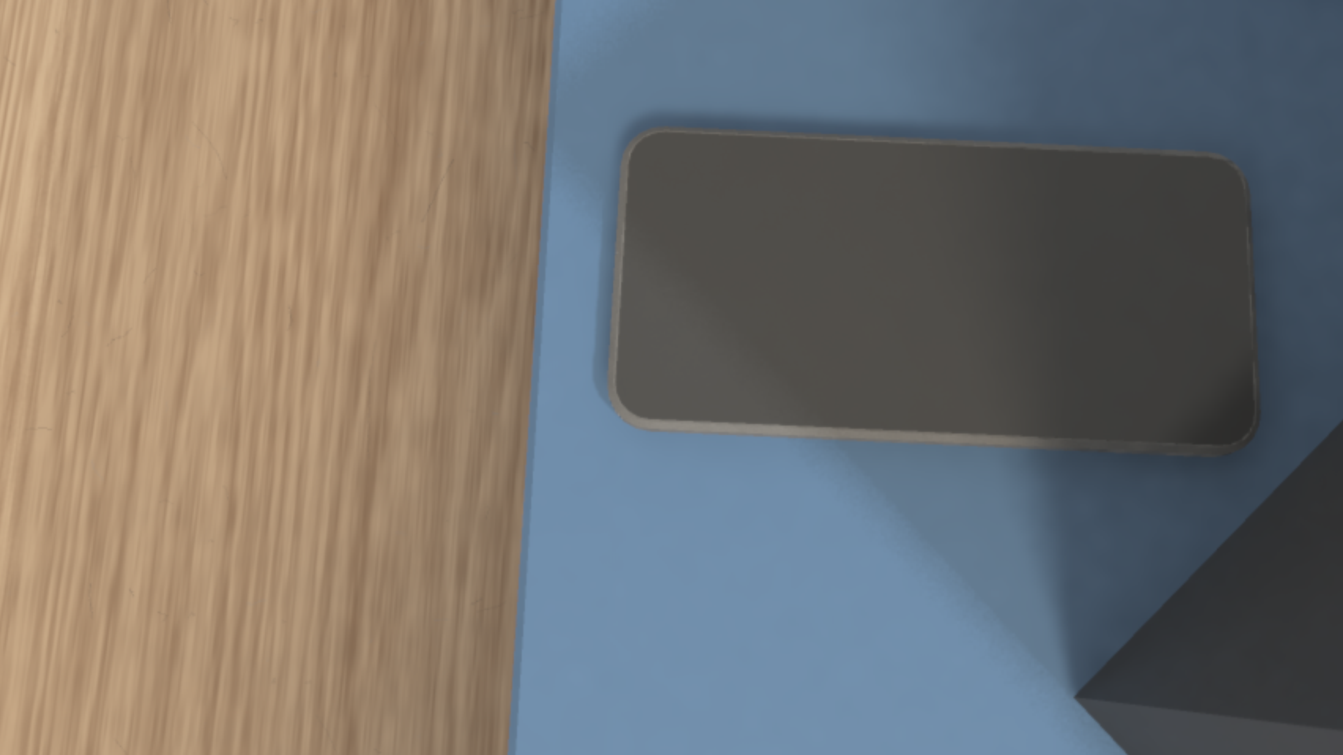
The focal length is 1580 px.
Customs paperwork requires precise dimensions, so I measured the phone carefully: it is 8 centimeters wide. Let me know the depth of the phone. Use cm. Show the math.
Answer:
True span = 8.0 cm, as given
Edge pixels: (931, 444), (945, 138)
Span in the image = √((945 − 931)² + (444 − 138)²) = 306 px
Depth = focal length × true span / span in the image = 1580 × 8.0 / 306 = 41.3 cm
